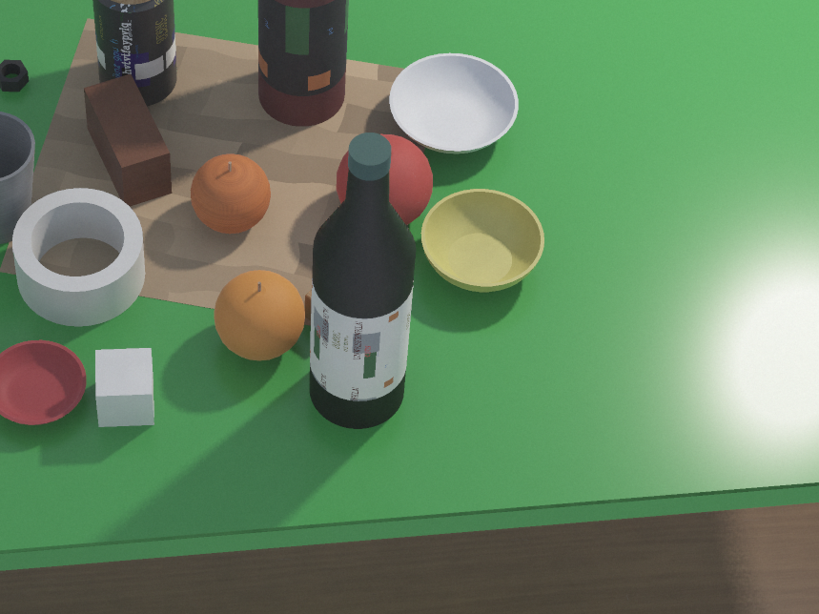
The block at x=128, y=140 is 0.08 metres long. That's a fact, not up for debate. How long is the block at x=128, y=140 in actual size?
0.08 metres
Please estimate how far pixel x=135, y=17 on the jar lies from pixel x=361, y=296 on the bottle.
Approx. 0.28 metres
